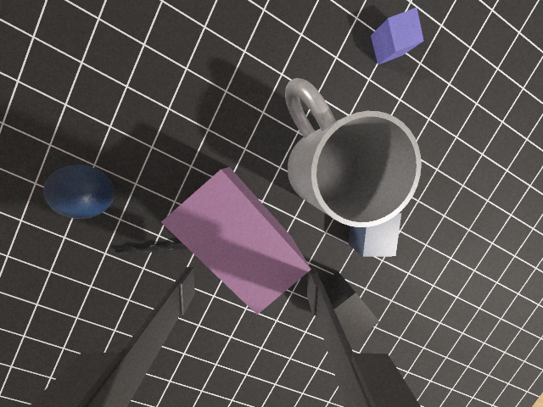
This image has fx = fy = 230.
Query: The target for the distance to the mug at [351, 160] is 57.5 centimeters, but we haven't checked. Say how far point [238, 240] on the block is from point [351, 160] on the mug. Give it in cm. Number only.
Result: 12.7
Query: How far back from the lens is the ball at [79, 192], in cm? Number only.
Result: 15.1
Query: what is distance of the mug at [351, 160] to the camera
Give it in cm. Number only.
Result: 20.2
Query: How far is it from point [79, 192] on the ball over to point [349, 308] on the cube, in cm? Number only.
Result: 22
